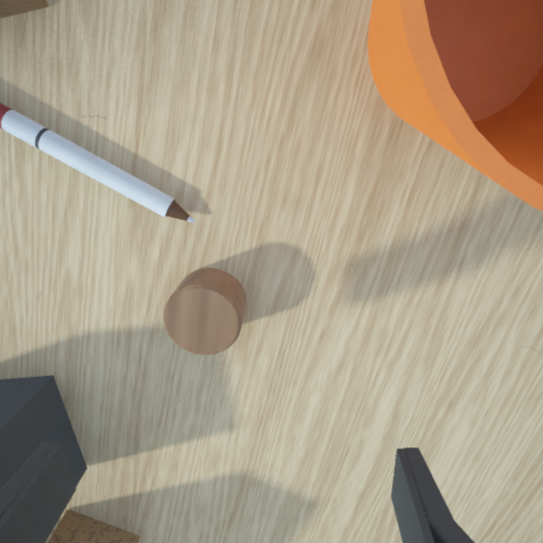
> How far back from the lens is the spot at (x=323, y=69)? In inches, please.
around 5.3 inches
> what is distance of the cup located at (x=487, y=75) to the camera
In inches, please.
around 5 inches
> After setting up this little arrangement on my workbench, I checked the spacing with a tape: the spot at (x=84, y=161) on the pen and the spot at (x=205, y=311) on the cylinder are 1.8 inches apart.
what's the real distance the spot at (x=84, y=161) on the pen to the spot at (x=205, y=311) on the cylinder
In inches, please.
1.8 inches
